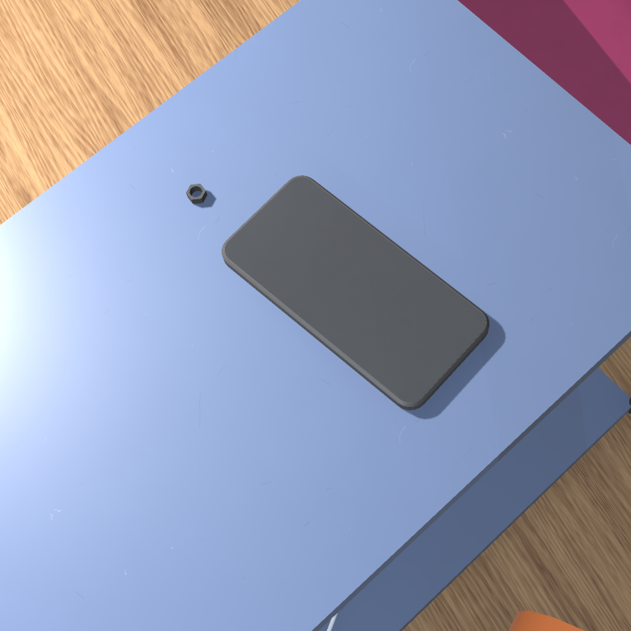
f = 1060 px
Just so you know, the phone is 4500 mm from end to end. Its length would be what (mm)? I think there's been a mix-up: it looks like 142 mm, not 4500 mm.
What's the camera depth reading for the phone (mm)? 564 mm.
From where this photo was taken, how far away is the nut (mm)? 592 mm.
